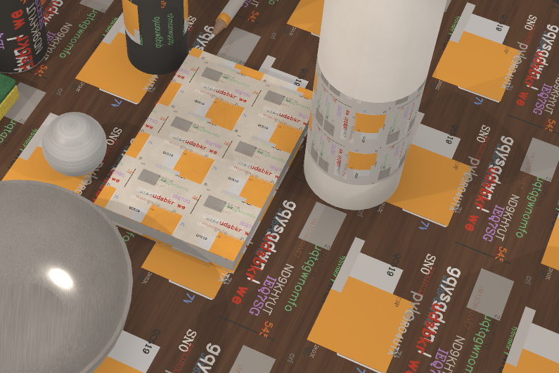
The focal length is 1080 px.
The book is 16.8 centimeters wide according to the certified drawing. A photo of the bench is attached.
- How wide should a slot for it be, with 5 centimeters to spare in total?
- That would be 21.8 centimeters.
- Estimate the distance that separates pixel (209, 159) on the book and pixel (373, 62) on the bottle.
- It comes to 26.9 centimeters.
